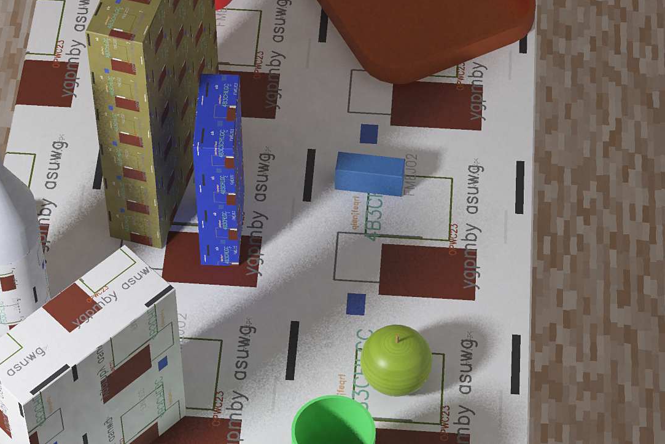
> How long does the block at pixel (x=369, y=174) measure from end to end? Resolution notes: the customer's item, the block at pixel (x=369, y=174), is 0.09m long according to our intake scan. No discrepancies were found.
0.09m.
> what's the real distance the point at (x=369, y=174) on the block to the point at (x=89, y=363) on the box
Around 0.58m.
